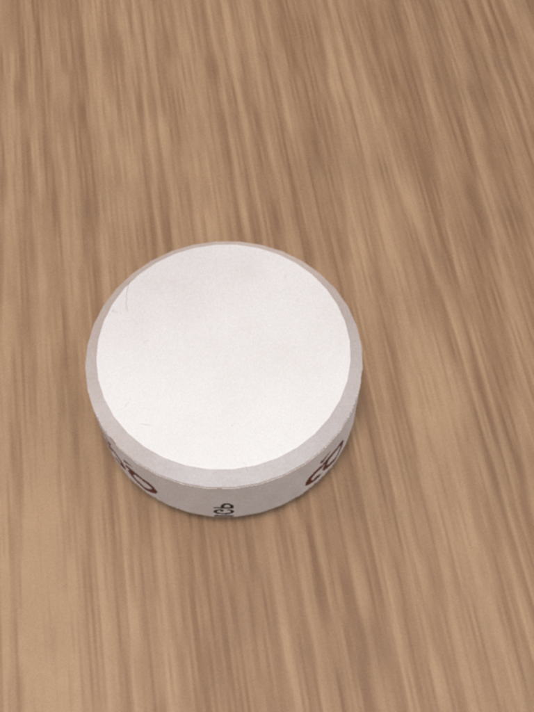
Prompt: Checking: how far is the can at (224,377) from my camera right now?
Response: Its depth is about 295 millimeters.

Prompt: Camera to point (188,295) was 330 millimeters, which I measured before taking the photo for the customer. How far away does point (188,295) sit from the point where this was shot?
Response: Using the given value, 330 millimeters.

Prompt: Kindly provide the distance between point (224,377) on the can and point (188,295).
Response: I get 33 millimeters.

